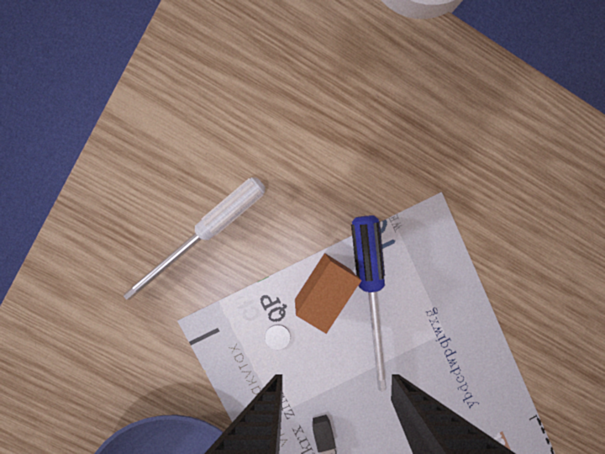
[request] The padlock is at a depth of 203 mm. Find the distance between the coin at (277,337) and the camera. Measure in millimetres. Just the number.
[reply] 261
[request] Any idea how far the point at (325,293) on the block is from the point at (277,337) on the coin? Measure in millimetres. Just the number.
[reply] 69
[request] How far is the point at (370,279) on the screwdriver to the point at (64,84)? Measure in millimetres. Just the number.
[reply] 1139
